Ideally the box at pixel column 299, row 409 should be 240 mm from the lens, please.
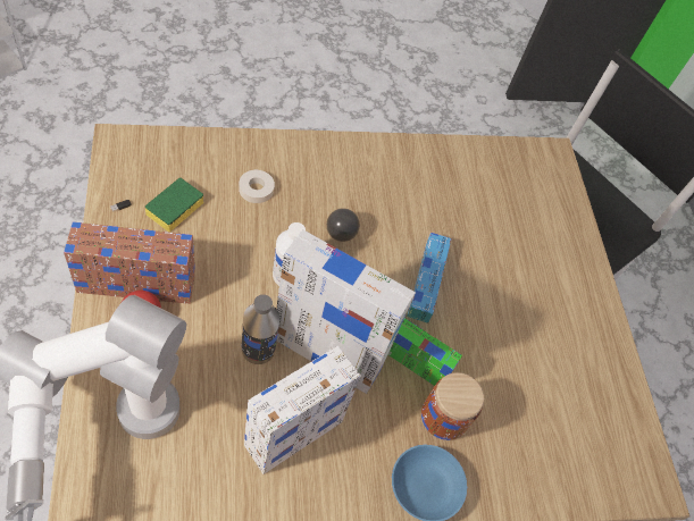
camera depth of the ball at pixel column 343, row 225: 1447 mm.
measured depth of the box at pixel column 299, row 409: 1085 mm.
